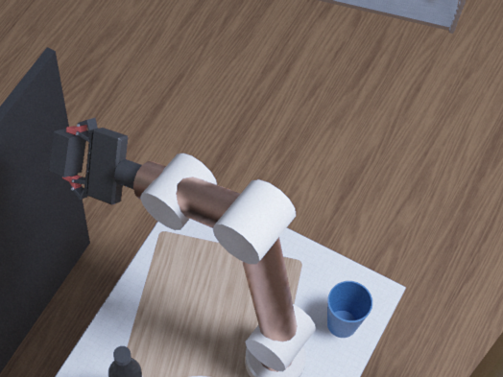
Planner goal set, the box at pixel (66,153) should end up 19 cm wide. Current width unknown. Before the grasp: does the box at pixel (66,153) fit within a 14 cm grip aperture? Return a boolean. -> True
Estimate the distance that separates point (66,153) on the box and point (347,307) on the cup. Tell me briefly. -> roughly 63 cm
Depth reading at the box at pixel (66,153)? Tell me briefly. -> Approximately 182 cm.
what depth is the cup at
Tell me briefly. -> Maybe 204 cm.
